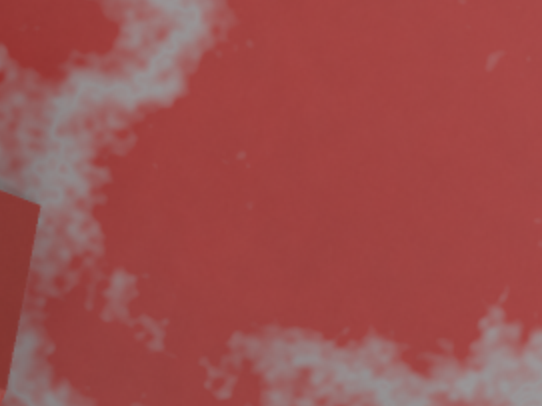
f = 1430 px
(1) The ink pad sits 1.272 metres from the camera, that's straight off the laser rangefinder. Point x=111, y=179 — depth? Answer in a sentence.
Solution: The range from the camera to point x=111, y=179 is 0.208 metres.
